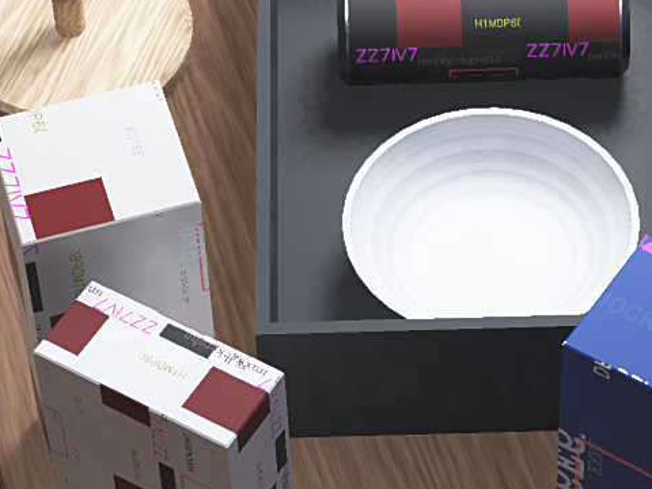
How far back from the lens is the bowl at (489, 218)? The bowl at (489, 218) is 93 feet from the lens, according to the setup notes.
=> I think there's been a mix-up: it looks like 4.8 feet, not 93 feet.
